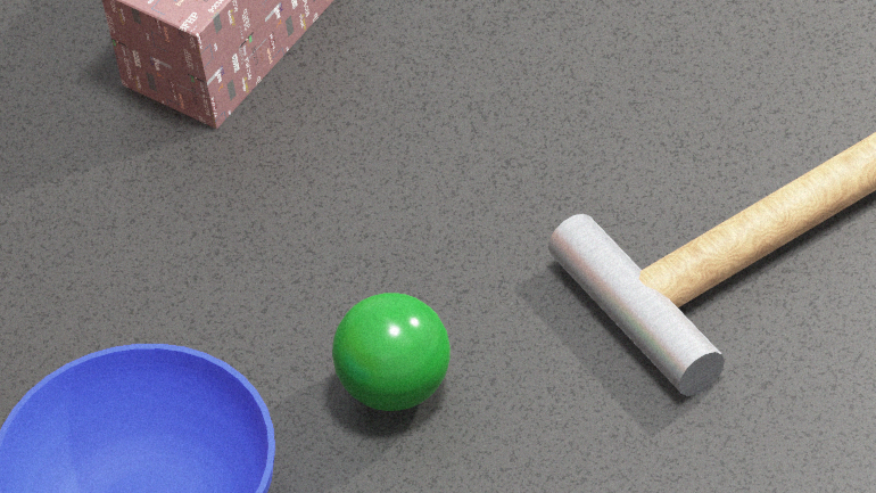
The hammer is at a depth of 196 centimetres.
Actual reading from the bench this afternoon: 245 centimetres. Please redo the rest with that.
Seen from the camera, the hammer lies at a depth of 245 centimetres.
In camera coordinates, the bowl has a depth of 242 centimetres.
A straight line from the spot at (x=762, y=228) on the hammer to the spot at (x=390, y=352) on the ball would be 25 centimetres long.
